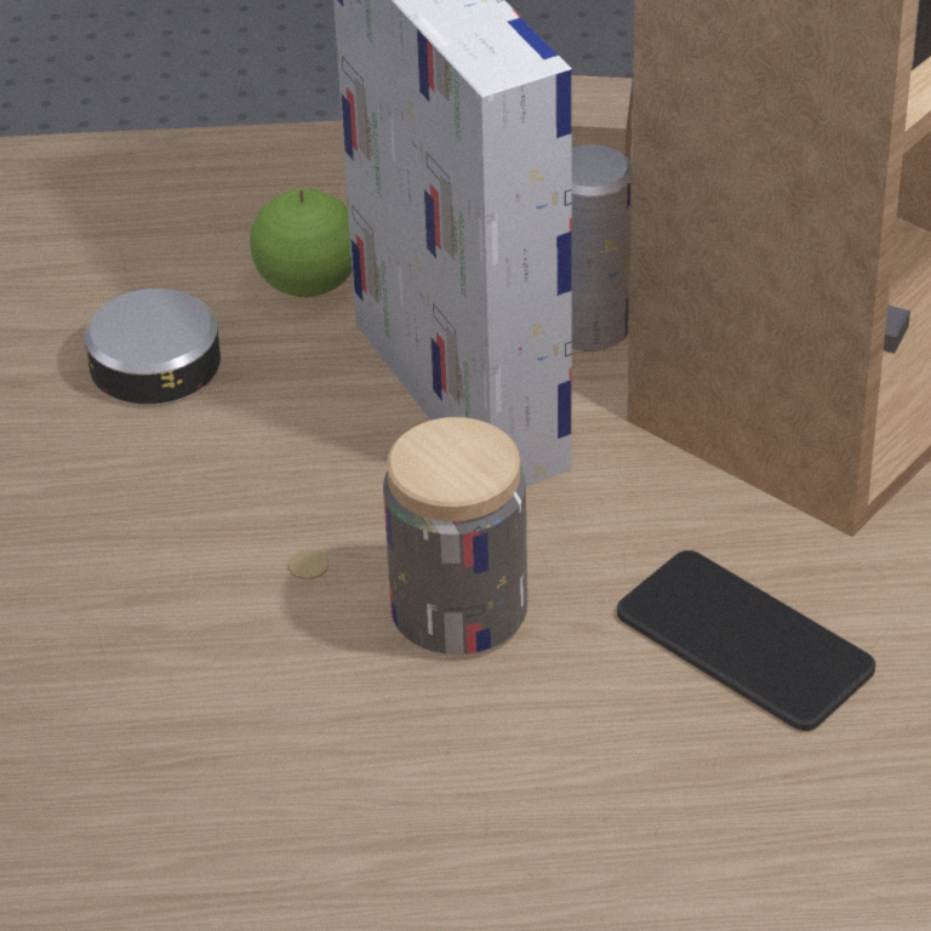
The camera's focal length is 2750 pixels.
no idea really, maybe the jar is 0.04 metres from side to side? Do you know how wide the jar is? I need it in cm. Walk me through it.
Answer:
Distance ≈ 155.6 cm
Edge pixels: (387, 537), (526, 534)
Size in the image = sqrt((526 - 387)^2 + (537 - 534)^2) = 139 px
Real size = distance * size in the image / focal length = 155.6 * 139 / 2750 = 7.9 cm
